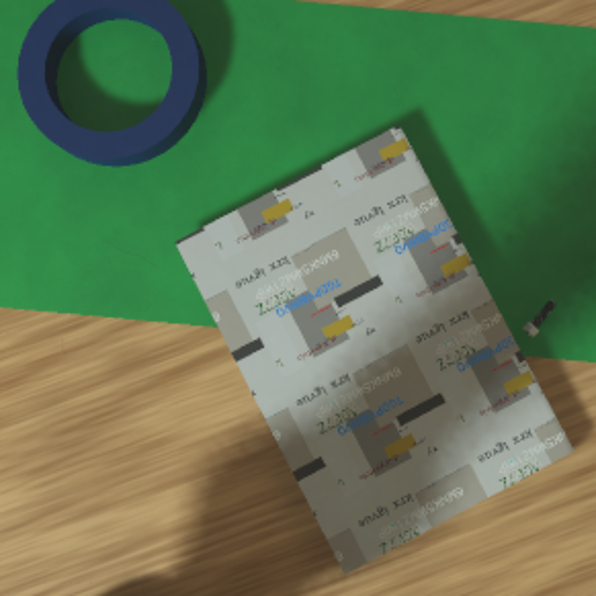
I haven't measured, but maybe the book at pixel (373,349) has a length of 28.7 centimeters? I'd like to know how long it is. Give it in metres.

It's 0.219m long.

